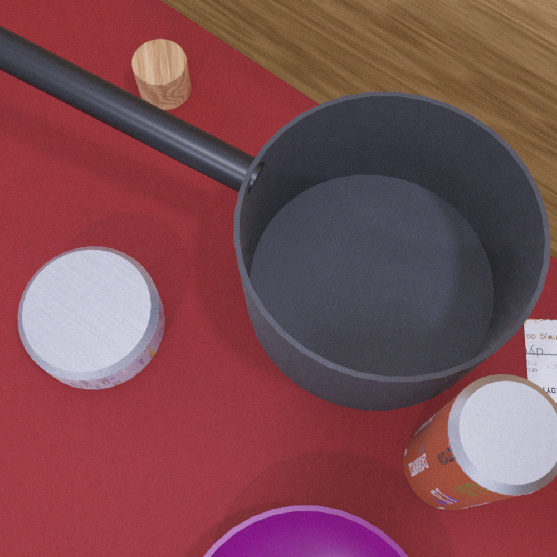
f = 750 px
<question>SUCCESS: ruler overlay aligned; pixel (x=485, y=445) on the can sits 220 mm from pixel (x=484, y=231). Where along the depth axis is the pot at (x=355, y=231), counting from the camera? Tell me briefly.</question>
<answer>That's 562 mm.</answer>
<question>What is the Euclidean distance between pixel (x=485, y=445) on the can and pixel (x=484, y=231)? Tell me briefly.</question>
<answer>I get 220 mm.</answer>
